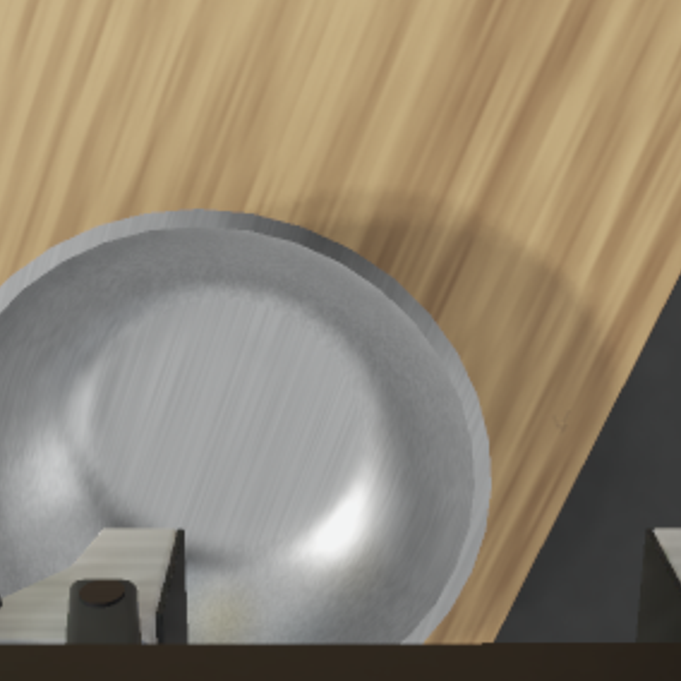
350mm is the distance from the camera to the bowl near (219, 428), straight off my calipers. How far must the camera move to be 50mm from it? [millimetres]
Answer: Going by the figure you gave, it's 300mm.
